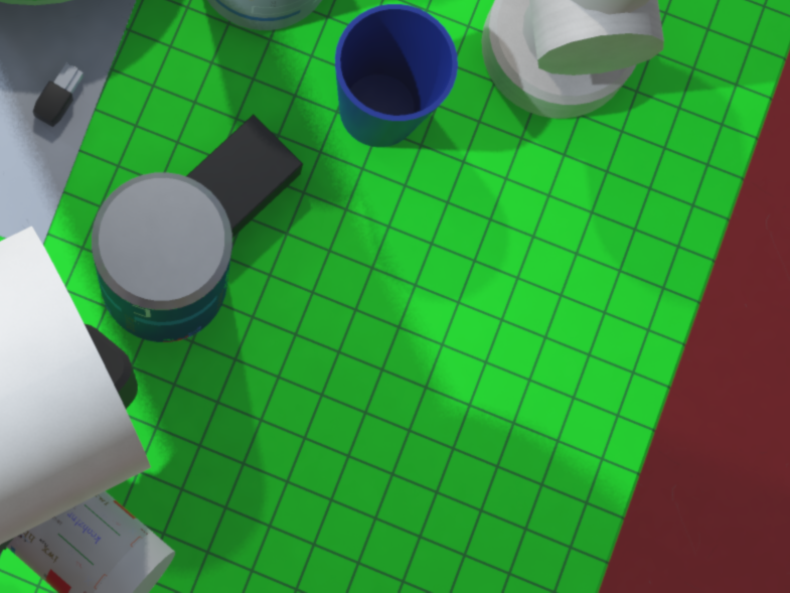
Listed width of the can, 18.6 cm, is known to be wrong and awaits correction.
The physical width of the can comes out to 7.1 cm.
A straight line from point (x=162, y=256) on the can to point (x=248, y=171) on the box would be 11.9 cm long.
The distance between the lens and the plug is 104.5 cm.
